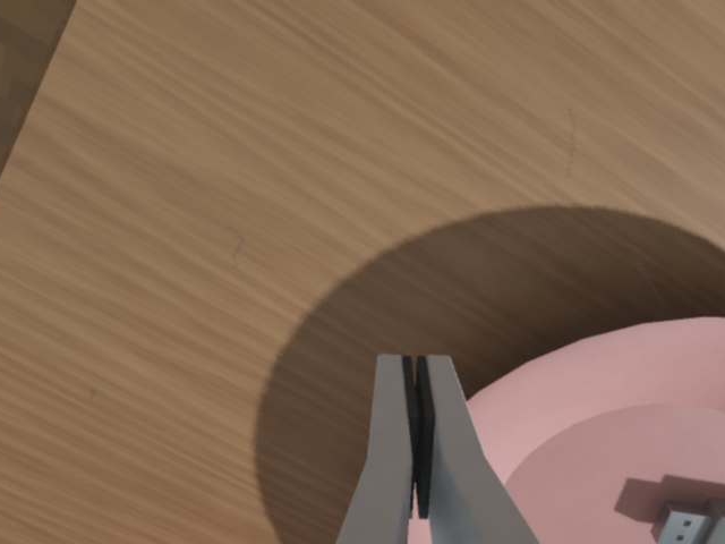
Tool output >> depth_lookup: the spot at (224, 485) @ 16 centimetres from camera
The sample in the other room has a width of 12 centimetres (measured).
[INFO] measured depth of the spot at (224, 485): 16 centimetres
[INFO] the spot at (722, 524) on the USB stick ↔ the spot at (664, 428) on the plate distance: 2.5 centimetres
